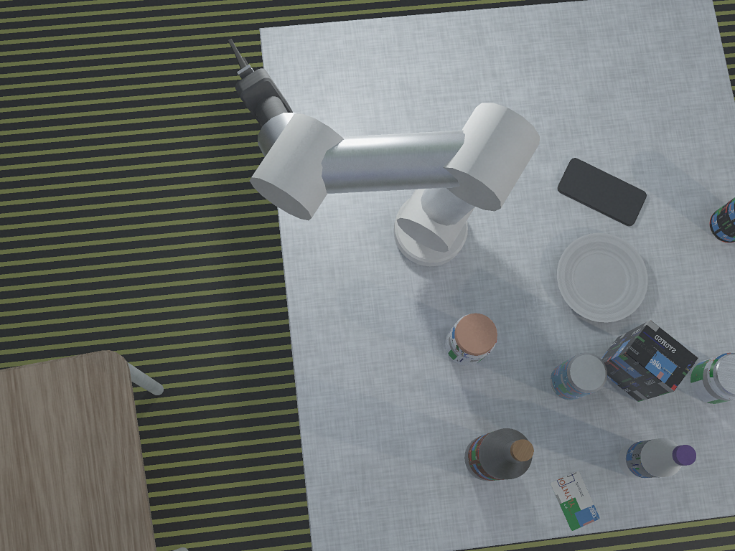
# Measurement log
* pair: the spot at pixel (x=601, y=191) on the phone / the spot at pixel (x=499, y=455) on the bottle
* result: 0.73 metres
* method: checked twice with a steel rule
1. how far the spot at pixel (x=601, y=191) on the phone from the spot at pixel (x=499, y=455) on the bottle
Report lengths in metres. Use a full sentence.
In the real scene, the spot at pixel (x=601, y=191) on the phone and the spot at pixel (x=499, y=455) on the bottle are separated by 0.73 metres, point to point.
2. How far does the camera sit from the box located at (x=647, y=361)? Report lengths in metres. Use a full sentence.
The camera depth at the box located at (x=647, y=361) is 1.86 metres.
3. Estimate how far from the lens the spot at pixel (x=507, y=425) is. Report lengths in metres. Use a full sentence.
Relative to the camera, the spot at pixel (x=507, y=425) sits at a depth of 2.03 metres.
